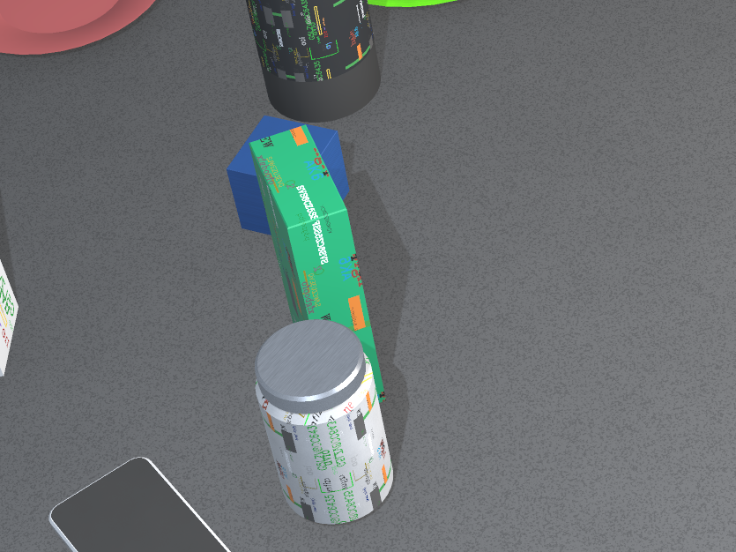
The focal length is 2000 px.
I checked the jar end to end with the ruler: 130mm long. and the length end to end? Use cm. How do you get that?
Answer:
Physical size ≈ 13.0 cm (your figure)
So the length is 13.0 cm.
